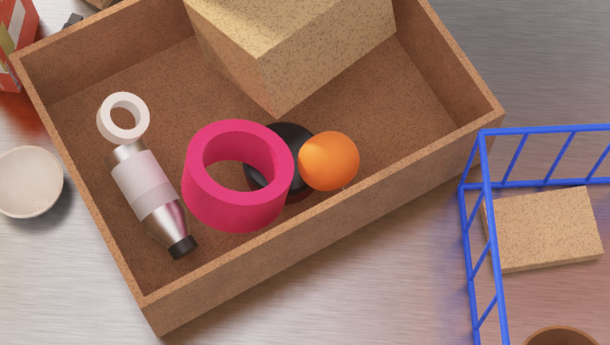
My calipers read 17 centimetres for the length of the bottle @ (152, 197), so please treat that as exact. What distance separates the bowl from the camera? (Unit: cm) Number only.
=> 146.7
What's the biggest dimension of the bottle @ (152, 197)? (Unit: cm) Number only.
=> 17
